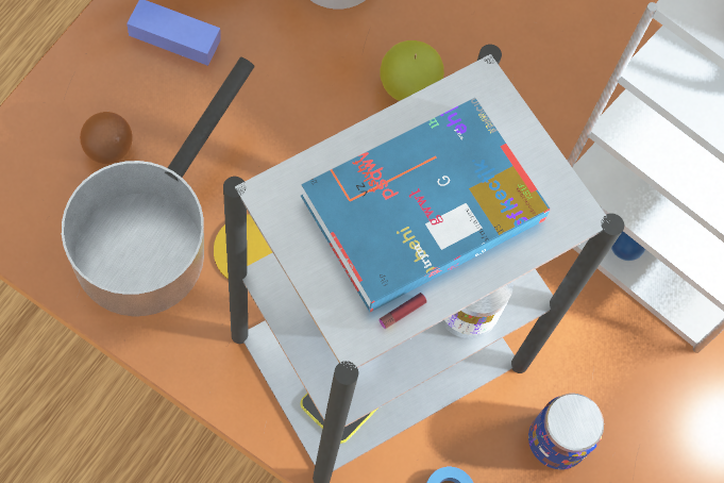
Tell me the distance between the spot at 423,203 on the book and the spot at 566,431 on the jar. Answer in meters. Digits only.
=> 0.46
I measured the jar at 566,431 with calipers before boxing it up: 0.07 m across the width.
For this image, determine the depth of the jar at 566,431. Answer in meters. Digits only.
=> 1.61
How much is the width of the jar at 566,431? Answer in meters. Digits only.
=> 0.07
